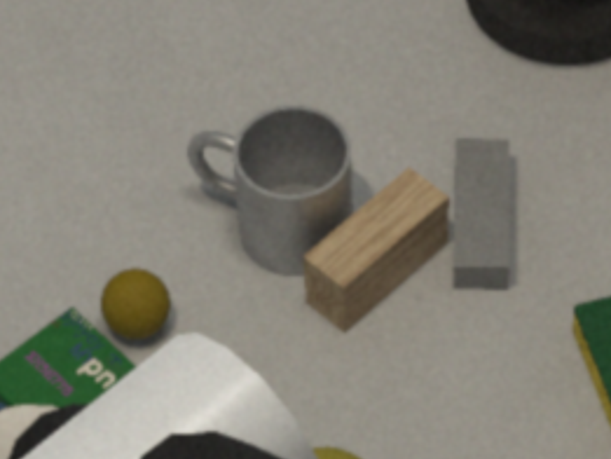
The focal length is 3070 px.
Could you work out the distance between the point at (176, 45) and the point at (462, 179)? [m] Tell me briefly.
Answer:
Somewhere around 0.23 m.
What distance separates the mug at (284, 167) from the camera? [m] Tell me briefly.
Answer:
1.93 m or so.
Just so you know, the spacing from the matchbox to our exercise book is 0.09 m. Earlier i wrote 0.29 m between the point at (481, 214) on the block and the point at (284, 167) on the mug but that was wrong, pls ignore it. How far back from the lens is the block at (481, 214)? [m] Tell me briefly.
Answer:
About 1.9 m.
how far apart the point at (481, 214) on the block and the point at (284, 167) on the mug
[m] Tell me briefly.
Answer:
Around 0.13 m, point to point.
